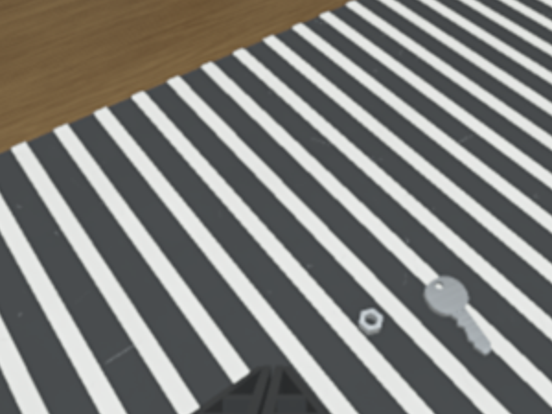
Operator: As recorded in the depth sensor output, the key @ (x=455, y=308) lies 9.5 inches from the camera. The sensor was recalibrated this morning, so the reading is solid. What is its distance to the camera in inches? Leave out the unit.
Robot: 9.5
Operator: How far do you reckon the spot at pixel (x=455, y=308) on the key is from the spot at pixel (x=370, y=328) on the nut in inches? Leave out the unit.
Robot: 1.4
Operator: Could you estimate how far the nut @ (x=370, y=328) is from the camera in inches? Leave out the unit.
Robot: 9.2
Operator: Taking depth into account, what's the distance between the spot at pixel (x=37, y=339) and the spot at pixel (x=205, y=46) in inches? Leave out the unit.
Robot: 54
